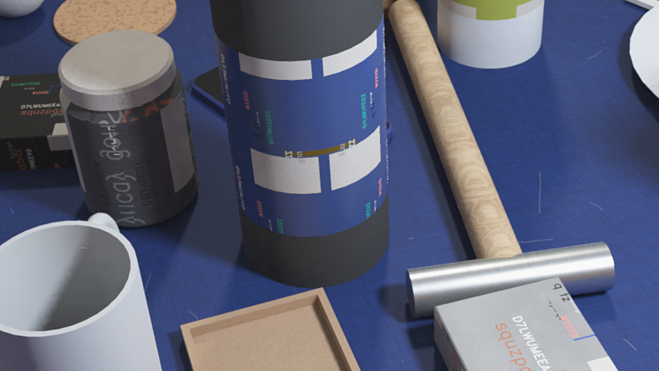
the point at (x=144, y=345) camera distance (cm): 52.7
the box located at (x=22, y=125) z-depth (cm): 72.6
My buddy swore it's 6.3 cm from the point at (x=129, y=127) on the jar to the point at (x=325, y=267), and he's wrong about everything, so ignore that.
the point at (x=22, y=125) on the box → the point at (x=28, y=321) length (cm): 20.4
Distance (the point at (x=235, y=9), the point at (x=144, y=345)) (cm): 16.6
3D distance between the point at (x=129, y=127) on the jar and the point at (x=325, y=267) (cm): 13.7
